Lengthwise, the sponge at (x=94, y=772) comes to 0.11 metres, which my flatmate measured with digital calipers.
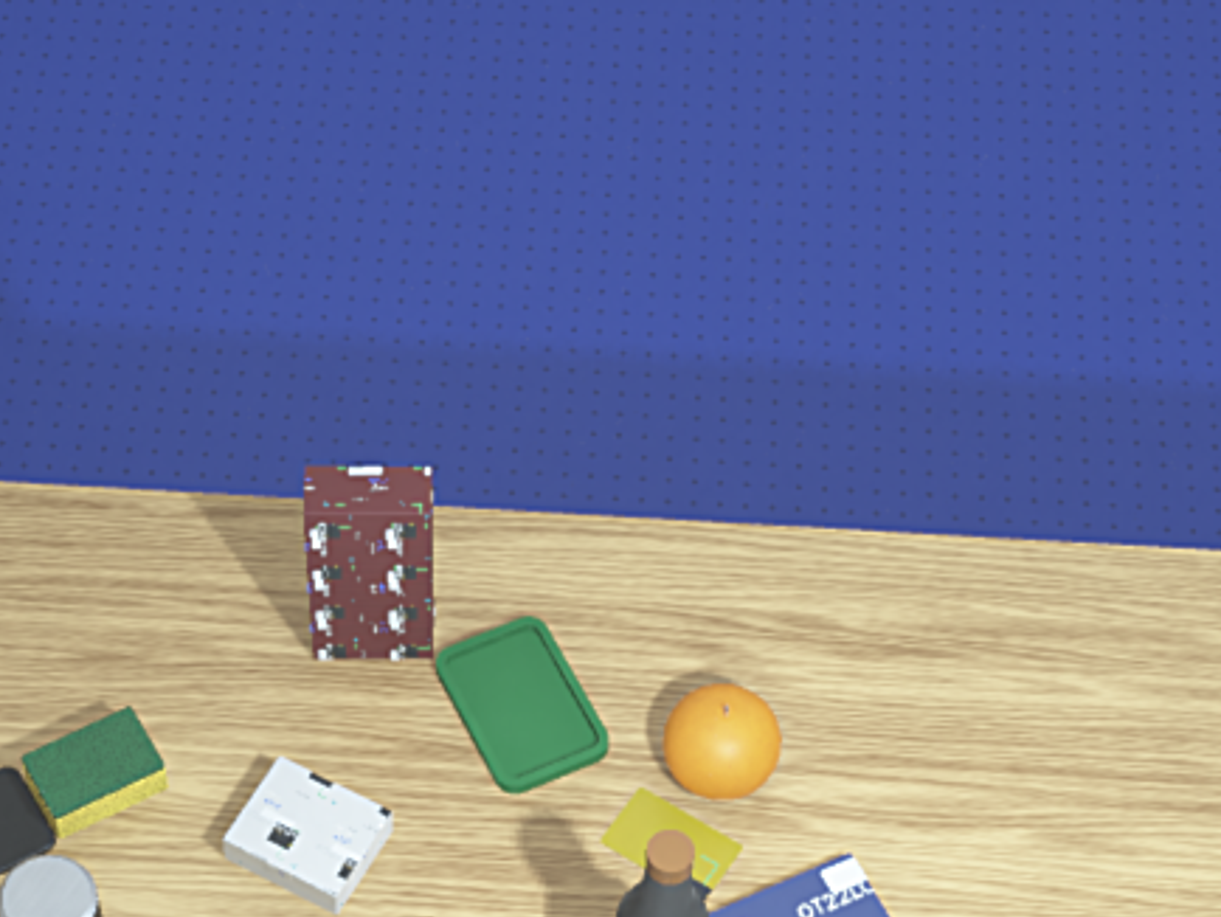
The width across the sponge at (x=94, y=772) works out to 0.08 metres.
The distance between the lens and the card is 2.89 metres.
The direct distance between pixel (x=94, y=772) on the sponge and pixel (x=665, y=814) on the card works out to 0.5 metres.
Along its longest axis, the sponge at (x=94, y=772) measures 0.11 metres.
